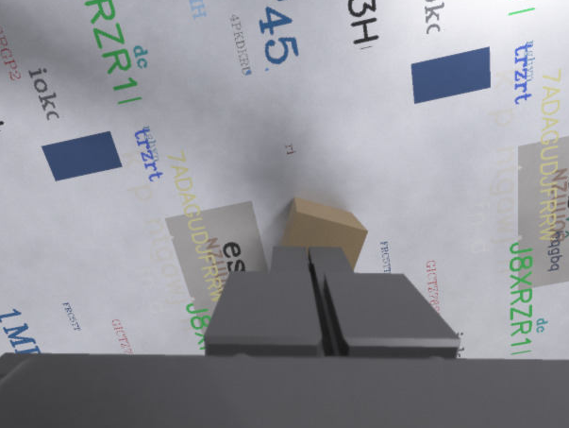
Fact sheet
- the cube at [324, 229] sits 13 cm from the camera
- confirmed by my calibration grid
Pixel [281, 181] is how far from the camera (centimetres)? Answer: 15.9
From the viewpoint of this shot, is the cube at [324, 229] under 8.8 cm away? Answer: no
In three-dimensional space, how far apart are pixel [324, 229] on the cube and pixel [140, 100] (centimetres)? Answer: 11.5
